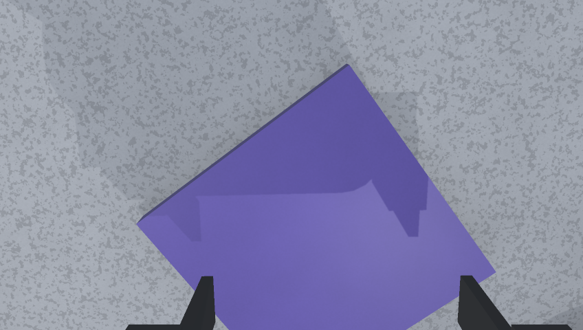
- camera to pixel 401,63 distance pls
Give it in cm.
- Roughly 19.4cm from the viewpoint.
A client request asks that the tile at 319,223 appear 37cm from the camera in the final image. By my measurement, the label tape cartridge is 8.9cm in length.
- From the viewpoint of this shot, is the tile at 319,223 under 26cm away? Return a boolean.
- True
